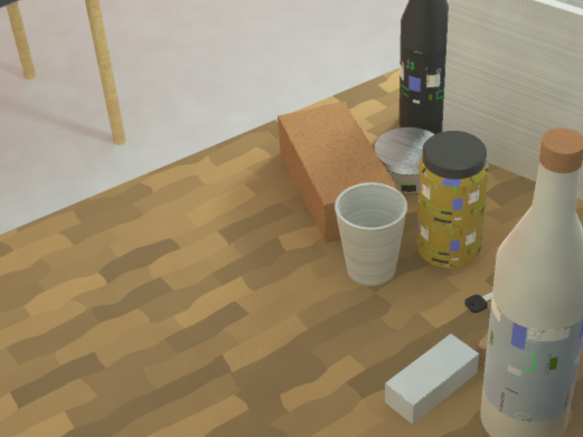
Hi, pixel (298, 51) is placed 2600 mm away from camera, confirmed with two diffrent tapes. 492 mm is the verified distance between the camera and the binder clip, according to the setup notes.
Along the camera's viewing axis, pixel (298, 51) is 2600 mm out.
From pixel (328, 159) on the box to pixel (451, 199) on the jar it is 171 mm.
